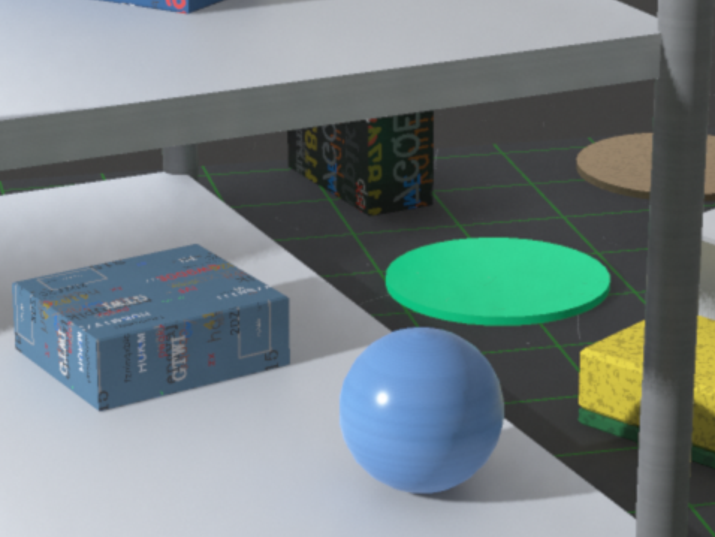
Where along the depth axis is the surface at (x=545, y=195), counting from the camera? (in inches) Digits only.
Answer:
46.4
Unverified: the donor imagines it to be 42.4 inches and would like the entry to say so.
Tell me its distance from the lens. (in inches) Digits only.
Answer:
46.4
